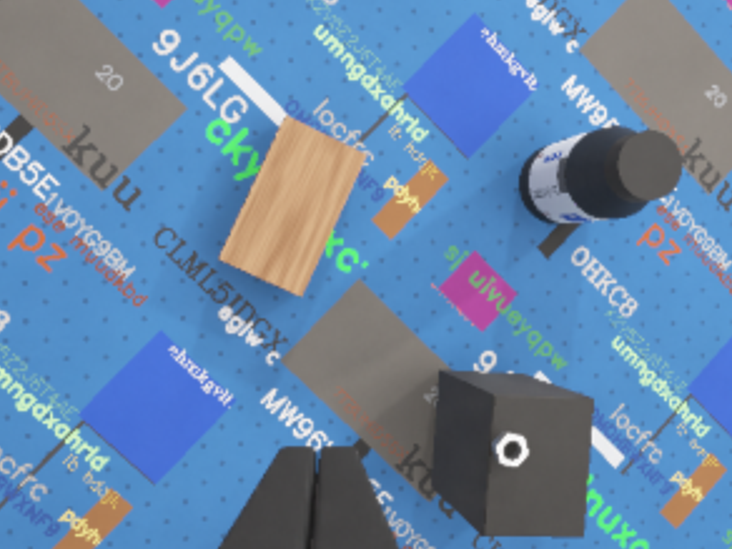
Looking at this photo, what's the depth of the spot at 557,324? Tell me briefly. The camera is 47.5 centimetres from the spot at 557,324.
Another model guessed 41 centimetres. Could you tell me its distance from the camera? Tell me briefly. It's roughly 47.5 centimetres from the lens.
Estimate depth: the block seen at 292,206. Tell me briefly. About 42.4 centimetres from the camera.
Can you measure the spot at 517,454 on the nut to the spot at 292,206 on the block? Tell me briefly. About 15.7 centimetres apart.
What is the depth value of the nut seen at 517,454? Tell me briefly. Close to 37.6 centimetres.
